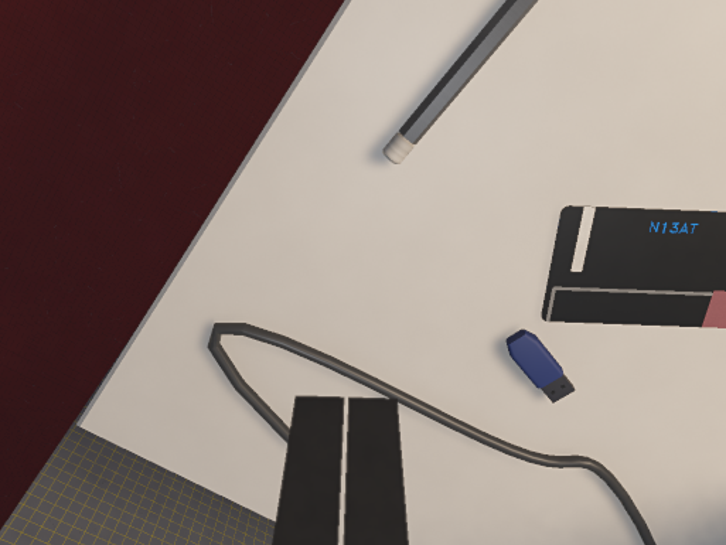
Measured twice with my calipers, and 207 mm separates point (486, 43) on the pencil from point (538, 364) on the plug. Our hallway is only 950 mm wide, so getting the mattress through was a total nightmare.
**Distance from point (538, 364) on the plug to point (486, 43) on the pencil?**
207 mm.

